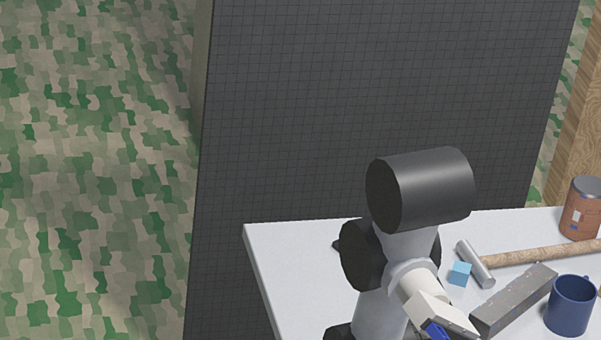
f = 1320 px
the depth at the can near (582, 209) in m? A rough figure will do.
2.4

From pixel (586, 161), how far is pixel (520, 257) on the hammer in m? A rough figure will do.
1.4

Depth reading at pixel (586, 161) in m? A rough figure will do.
3.7

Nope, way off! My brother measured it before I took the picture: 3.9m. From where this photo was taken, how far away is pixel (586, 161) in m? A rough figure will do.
3.9

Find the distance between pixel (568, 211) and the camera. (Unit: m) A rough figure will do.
2.6

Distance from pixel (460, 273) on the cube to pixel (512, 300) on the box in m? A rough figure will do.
0.1

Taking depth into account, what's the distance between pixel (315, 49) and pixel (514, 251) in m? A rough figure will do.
0.6

